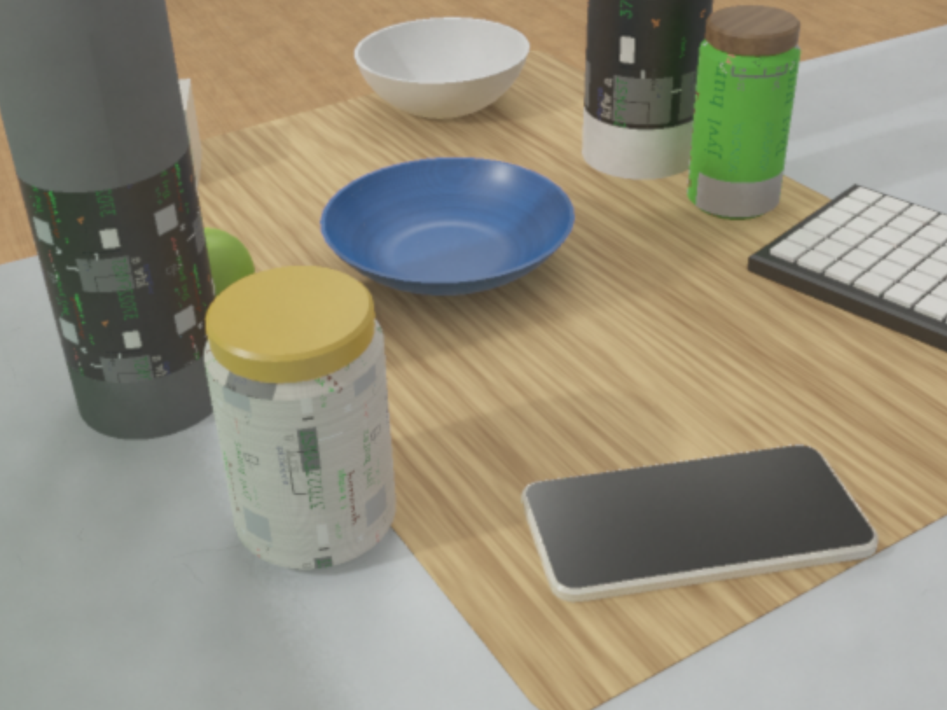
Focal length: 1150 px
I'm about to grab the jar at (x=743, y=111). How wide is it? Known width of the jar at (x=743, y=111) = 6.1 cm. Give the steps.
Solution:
True size: about 6.1 cm (given)
So the width is 6.1 cm.
